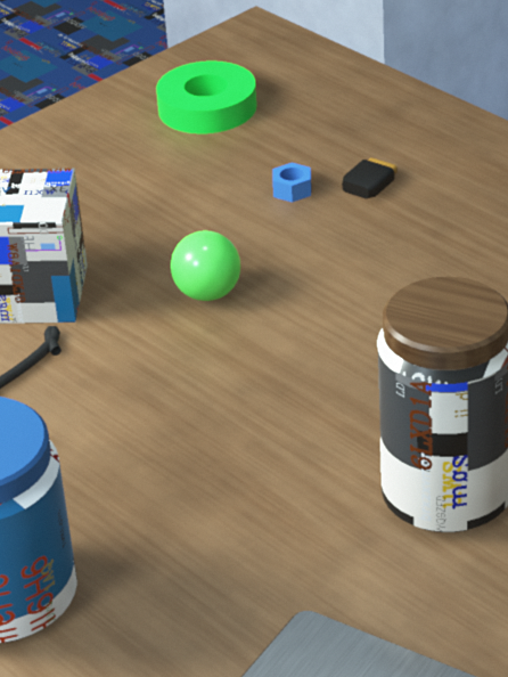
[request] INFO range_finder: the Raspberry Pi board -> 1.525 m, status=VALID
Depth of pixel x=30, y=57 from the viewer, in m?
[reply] 3.089 m
